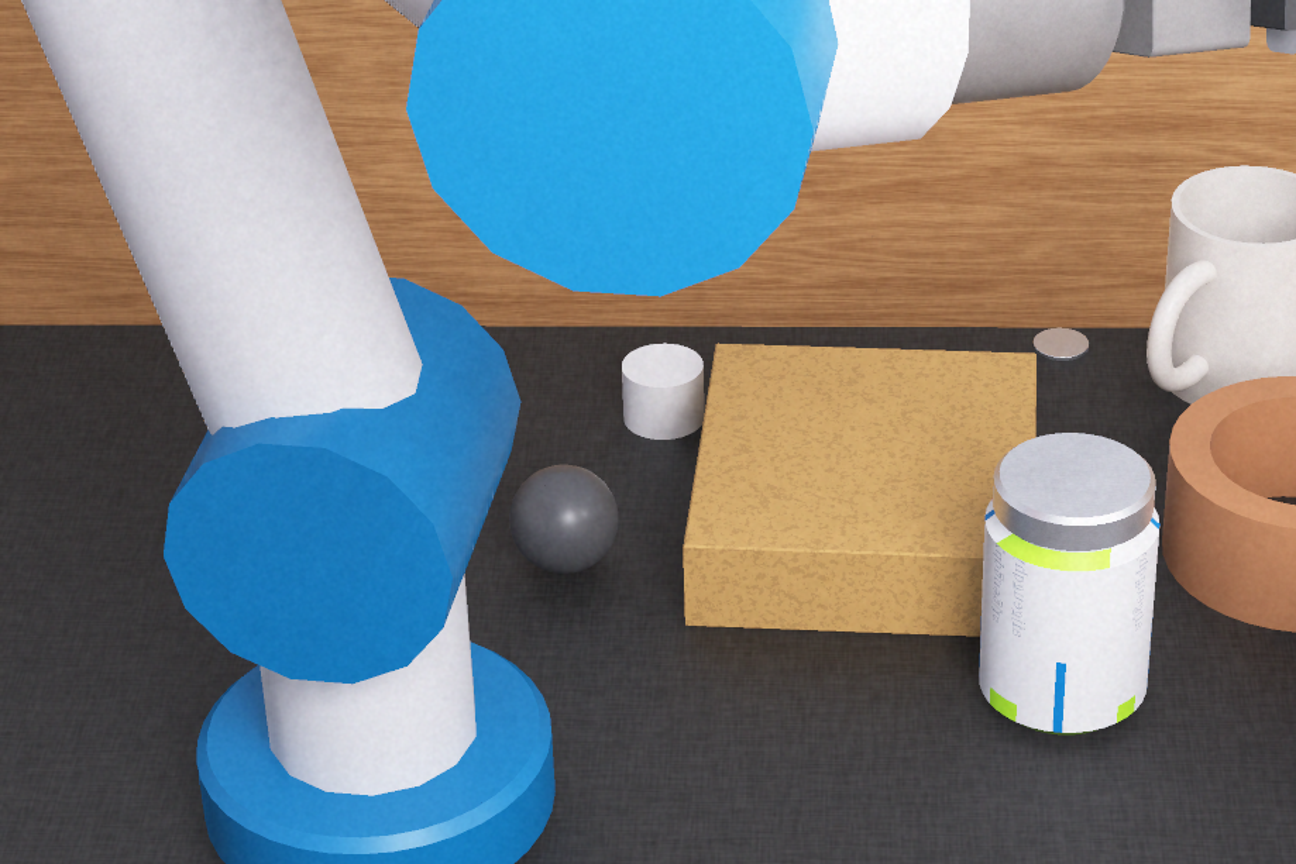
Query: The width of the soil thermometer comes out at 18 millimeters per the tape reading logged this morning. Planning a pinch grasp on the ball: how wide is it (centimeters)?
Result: For the ball, the width is 4.2 cm.
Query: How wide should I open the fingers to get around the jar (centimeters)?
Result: Width-wise, the jar comes in at 6.1 cm.
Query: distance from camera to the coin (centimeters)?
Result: The camera sees the coin at a depth of 139.1 cm.
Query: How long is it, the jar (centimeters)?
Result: The overall length of the jar works out to 11 cm.
